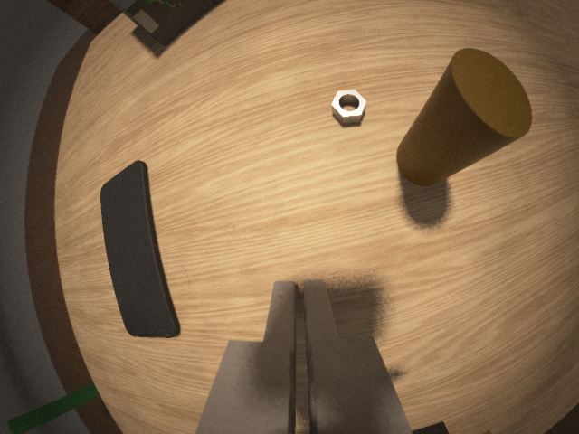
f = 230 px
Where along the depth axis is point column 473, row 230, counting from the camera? Around 11.1 centimetres
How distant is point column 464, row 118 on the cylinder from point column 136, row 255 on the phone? Around 21.7 centimetres
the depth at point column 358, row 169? Around 13 centimetres
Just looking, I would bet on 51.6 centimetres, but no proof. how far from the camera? Around 13 centimetres
